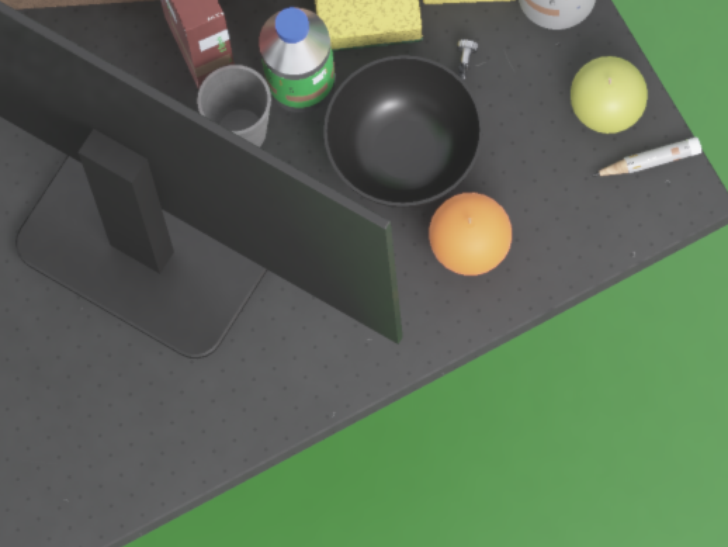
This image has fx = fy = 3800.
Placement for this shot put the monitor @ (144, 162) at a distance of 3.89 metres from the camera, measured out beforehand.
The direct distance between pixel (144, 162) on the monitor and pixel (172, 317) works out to 0.33 metres.
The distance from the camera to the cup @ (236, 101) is 4.23 metres.
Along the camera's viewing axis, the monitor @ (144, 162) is 3.89 metres out.
